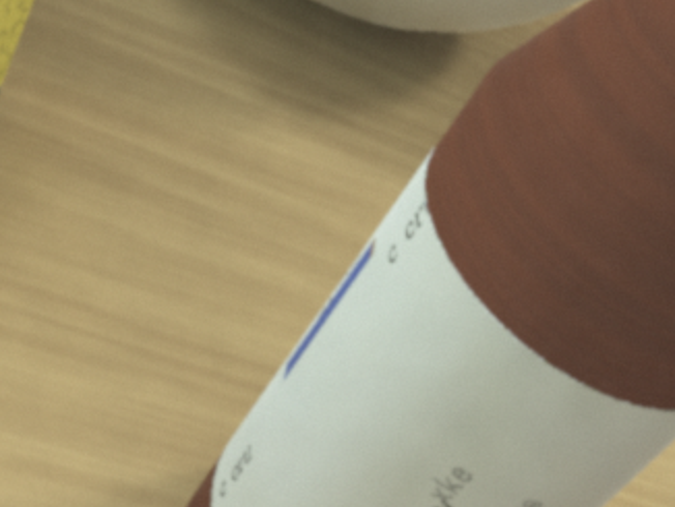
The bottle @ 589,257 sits 10.8 cm from the camera.
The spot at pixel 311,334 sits 14.8 cm from the camera.
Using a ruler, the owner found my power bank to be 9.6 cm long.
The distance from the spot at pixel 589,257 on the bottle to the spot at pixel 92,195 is 13 cm.
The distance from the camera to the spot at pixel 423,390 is 12.6 cm.
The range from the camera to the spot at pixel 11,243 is 20 cm.
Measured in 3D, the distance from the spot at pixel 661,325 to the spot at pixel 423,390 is 2.9 cm.
